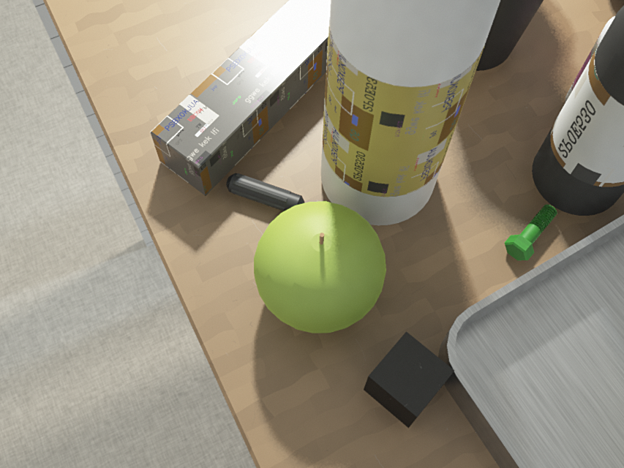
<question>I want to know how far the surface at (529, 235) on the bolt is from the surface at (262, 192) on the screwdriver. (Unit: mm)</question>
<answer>I'd say 169 millimeters.</answer>
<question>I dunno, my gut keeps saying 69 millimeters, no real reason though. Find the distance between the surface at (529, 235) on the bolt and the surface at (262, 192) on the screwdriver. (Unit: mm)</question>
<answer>They're about 169 millimeters apart.</answer>
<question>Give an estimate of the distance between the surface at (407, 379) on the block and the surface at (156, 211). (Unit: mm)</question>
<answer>195 millimeters</answer>
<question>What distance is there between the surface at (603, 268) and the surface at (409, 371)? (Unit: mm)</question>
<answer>Around 152 millimeters.</answer>
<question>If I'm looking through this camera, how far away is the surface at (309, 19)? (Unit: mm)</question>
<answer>The surface at (309, 19) sits about 498 millimeters away.</answer>
